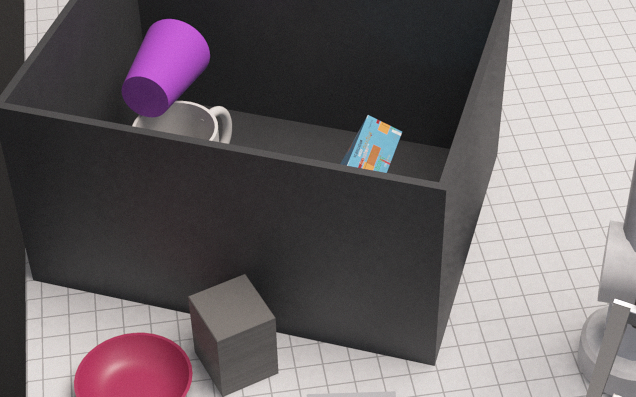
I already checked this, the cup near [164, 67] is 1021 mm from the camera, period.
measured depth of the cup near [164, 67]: 1021 mm
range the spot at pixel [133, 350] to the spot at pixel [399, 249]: 210 mm
